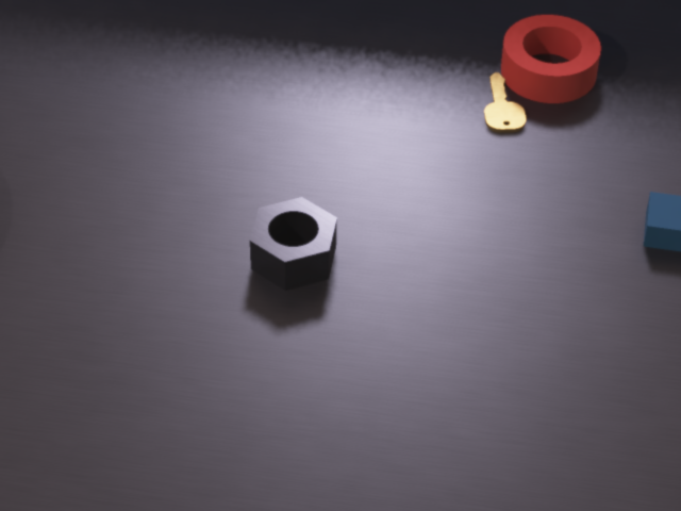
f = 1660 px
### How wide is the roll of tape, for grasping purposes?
2 inches

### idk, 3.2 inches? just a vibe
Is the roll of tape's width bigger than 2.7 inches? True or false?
false

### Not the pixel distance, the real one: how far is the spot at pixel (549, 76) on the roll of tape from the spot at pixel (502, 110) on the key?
1.2 inches

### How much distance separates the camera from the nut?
32 inches

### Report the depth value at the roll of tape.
34.7 inches

